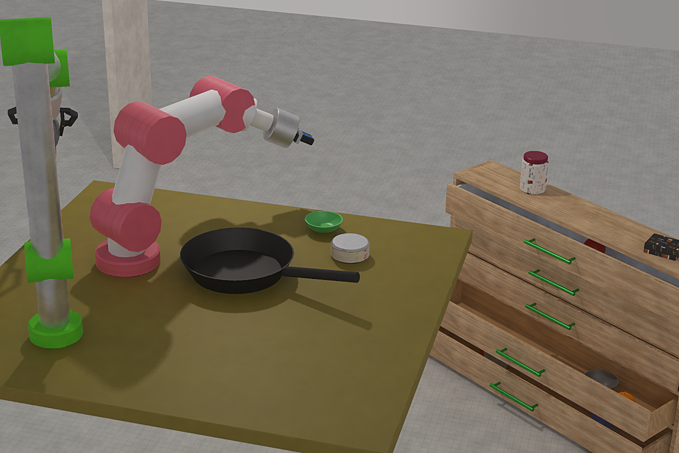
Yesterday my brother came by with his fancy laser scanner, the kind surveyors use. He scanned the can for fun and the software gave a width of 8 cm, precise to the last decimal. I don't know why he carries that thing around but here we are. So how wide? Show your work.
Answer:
True span ≈ 8.0 cm (as stated)
No estimate is needed, so the answer is 8.0 cm.
